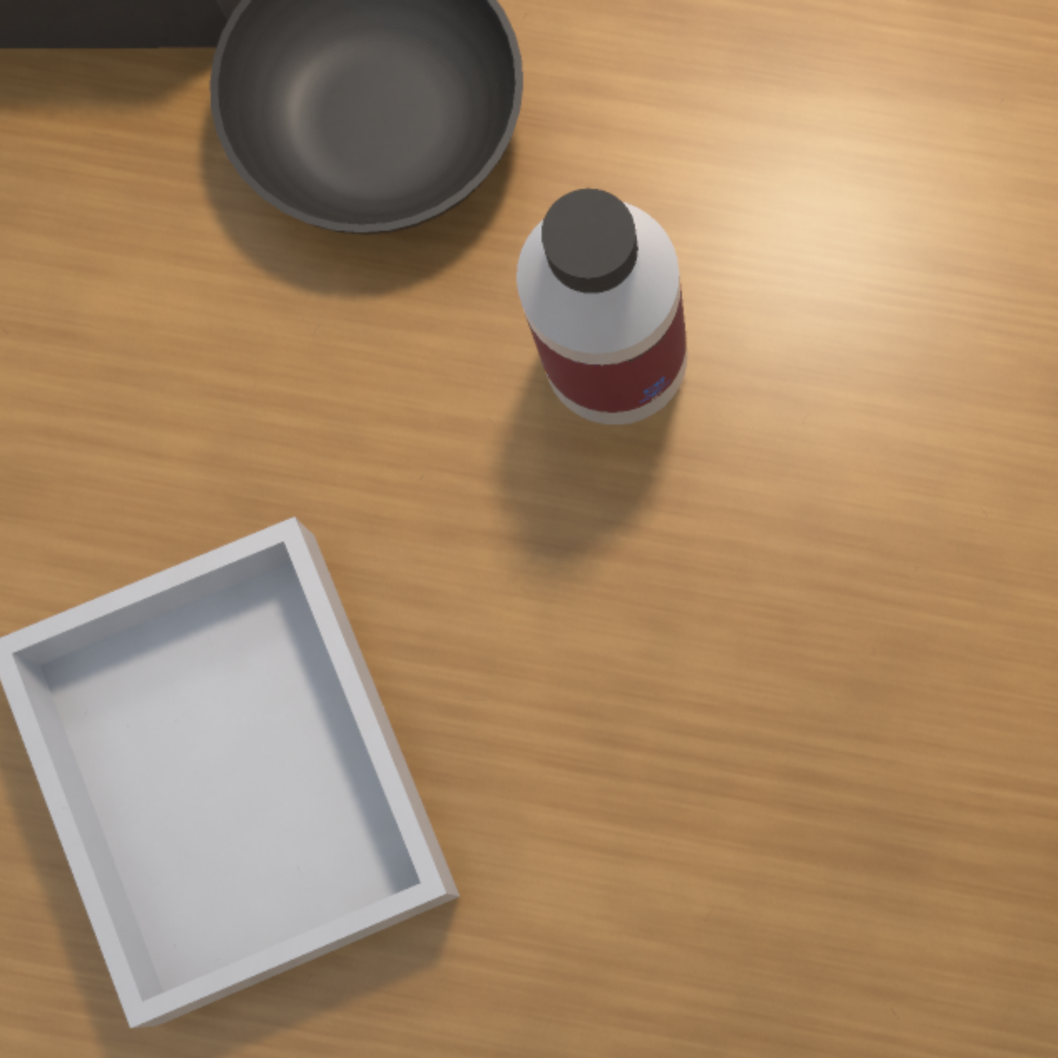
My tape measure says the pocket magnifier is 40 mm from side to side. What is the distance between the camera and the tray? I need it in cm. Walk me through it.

True span ≈ 12.1 cm
Edges: (61, 837), (383, 707)
Apparent span = √((383 - 61)² + (837 - 707)²) = 347 px
Focal length ≈ 1740 px
Distance from the camera = focal length × true span / apparent span = 1740 × 12.1 / 347 = 60.7 cm
